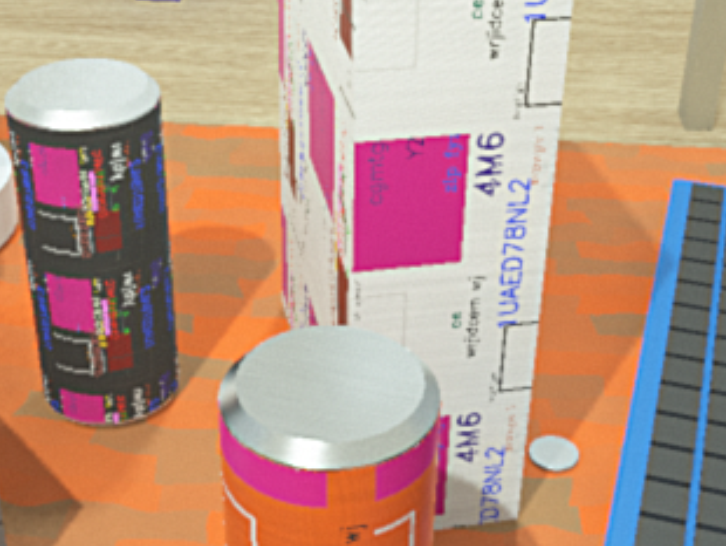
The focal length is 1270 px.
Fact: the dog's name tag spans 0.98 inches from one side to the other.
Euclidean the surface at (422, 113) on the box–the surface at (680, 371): 8 inches
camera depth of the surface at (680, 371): 20 inches
